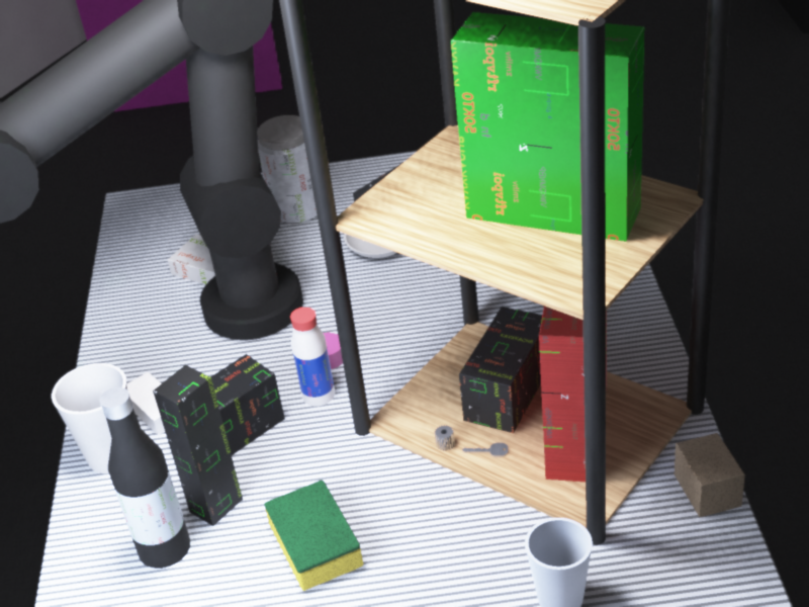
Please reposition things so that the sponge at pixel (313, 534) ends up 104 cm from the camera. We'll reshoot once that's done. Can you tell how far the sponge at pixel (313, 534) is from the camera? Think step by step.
Actual size ≈ 7.7 cm
Opposite edges: (281, 549), (345, 519)
Apparent size = √((345 - 281)² + (549 - 519)²) = 71 px
Focal length ≈ 1260 px
Distance from the camera = focal length × actual size / apparent size = 1260 × 7.7 / 71 = 136.6 cm
